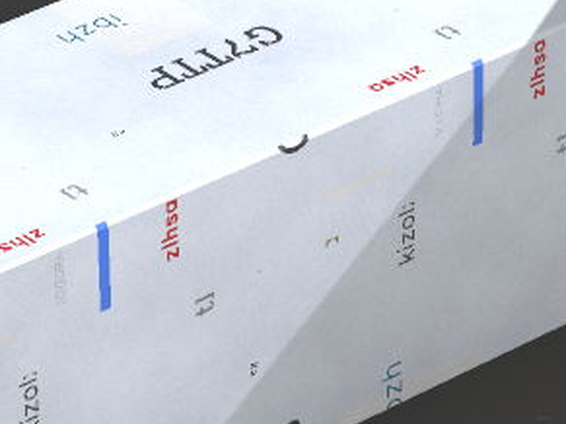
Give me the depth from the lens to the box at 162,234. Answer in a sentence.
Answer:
Relative to the camera, the box at 162,234 sits at a depth of 89 cm.
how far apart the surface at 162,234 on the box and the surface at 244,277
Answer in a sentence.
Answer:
The vector from the surface at 162,234 on the box to the surface at 244,277 has a length of 2.5 cm.
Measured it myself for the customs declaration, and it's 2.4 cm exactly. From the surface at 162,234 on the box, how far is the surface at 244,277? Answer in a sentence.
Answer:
The vector from the surface at 162,234 on the box to the surface at 244,277 has a length of 2.4 cm.
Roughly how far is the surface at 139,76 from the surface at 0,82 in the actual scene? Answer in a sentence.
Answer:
The Euclidean distance from the surface at 139,76 to the surface at 0,82 measures 2.5 cm.
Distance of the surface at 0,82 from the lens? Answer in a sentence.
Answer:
The surface at 0,82 sits 88.4 cm from the camera.
